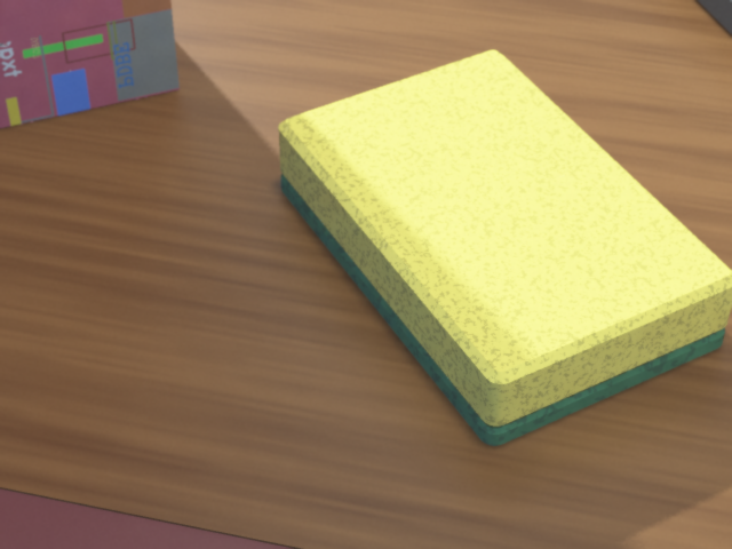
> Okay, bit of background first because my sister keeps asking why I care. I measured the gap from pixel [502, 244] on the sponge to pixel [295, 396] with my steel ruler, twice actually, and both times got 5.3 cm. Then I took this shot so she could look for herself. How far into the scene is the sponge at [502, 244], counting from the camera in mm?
320 millimeters
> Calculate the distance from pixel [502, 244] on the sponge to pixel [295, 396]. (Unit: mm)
53 millimeters
